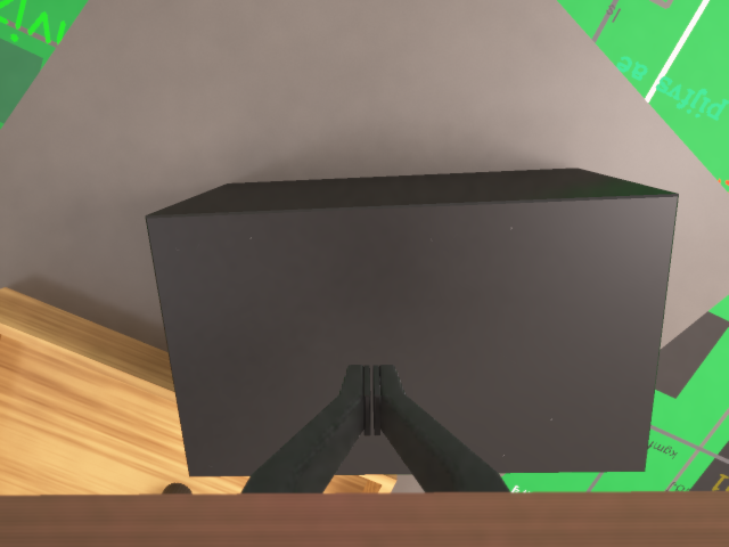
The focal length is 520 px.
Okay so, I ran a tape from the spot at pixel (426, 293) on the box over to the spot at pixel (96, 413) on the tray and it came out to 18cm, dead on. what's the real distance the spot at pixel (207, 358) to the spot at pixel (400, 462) 6.4cm
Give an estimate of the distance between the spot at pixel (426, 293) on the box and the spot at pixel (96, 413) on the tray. 18cm
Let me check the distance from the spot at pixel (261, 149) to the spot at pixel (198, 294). 8.1cm
